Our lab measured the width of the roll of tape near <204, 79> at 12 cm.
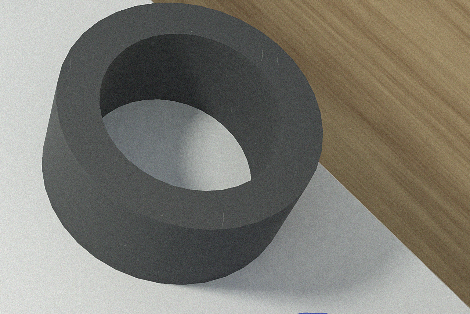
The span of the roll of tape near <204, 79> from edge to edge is 12 cm.
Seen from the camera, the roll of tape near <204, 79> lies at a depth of 51.7 cm.
